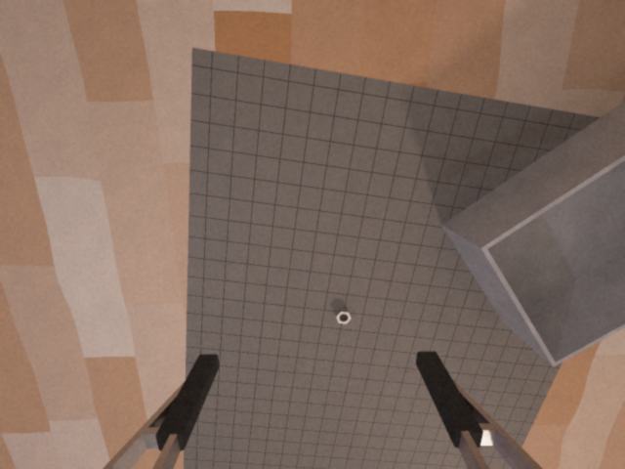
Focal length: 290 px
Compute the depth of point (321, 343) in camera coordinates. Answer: Close to 29.3 cm.
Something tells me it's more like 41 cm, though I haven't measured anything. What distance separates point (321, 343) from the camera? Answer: 29.3 cm or so.
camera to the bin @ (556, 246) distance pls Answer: Close to 26.7 cm.
